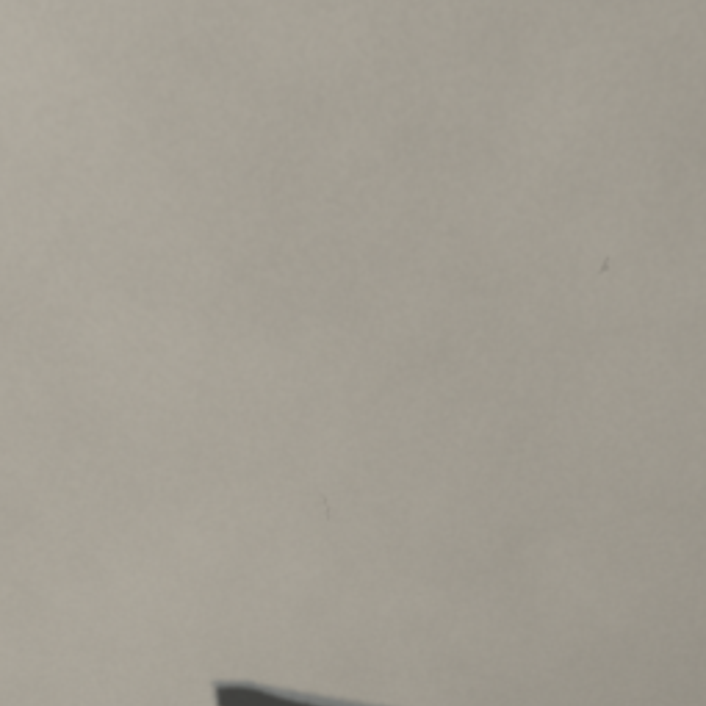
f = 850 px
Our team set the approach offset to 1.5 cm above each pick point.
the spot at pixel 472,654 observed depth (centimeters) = 12.6
